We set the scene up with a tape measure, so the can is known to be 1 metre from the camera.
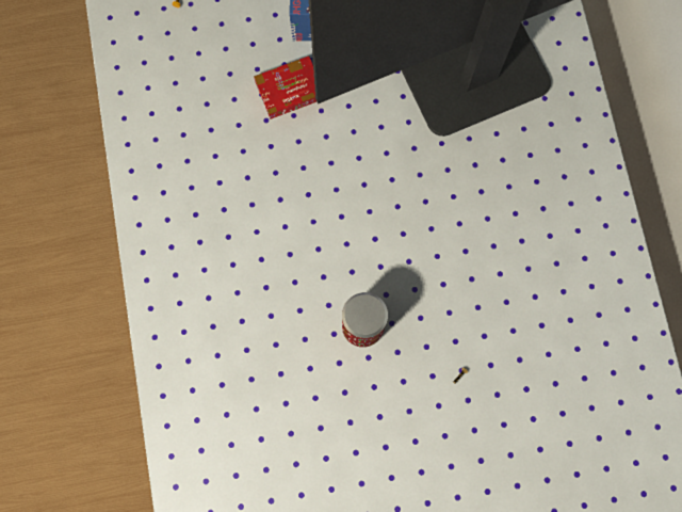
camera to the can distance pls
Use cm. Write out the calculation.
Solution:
Depth ≈ 100.0 cm (as stated)
So the depth is 100.0 cm.
